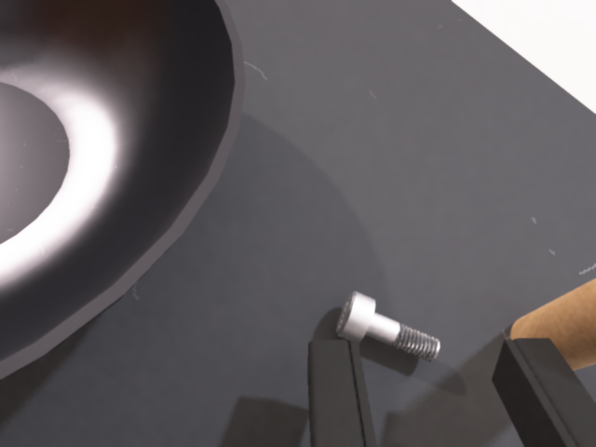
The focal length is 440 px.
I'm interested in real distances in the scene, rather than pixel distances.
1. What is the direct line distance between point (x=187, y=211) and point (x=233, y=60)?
About 0.053 m, straight-line.
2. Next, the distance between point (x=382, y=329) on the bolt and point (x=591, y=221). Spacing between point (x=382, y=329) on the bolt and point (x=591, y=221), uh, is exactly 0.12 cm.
That 0.12 cm doesn't fit this picture. I'd estimate 0.123 m.
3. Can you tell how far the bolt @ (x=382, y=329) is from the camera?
0.137 m from the camera.
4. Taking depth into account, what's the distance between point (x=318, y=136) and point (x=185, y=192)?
About 0.085 m, straight-line.
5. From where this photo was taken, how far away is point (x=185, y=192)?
The depth is 0.12 m.
